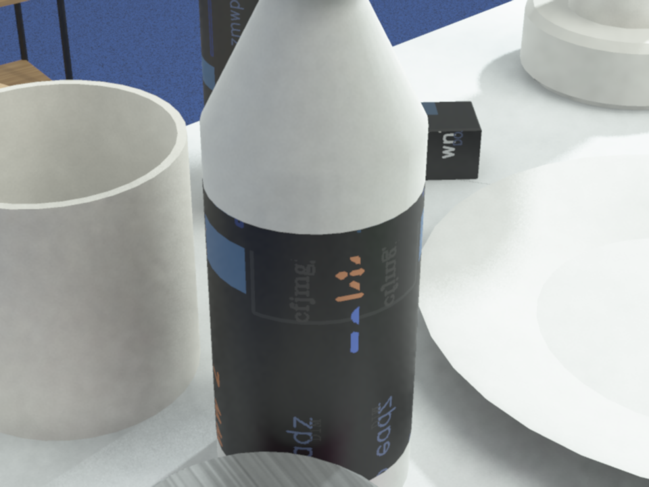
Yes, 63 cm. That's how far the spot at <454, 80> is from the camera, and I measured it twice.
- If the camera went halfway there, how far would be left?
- 31.5 cm
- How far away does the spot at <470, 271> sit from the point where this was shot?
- 45.9 cm
